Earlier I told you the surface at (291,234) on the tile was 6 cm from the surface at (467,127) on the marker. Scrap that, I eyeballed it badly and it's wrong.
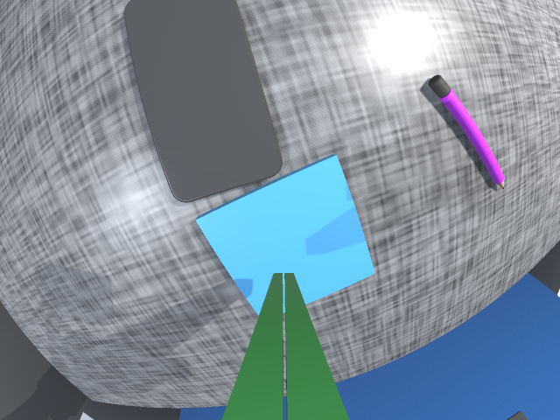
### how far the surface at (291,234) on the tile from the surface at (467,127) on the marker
16 cm.

